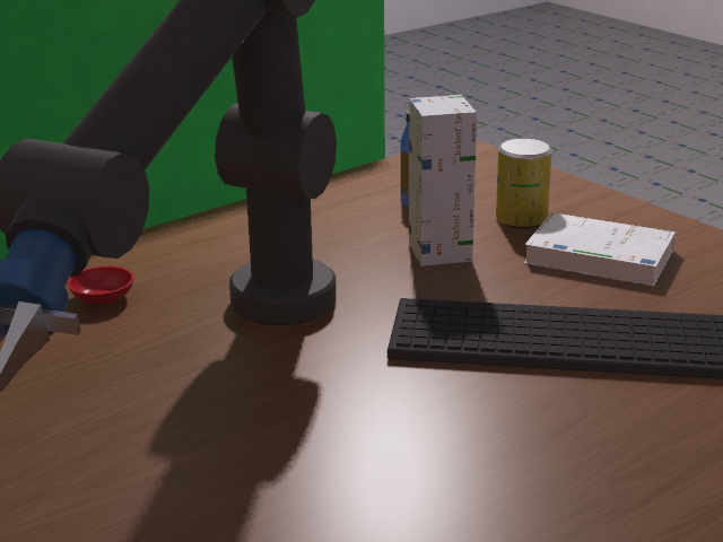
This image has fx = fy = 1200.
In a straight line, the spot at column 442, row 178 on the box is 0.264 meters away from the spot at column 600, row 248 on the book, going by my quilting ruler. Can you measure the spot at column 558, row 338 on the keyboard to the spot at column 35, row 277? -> I get 0.712 meters.
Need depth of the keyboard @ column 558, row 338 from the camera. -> It's 1.588 meters away.
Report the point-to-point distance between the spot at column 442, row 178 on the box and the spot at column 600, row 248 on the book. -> From what you told me, 0.264 meters.
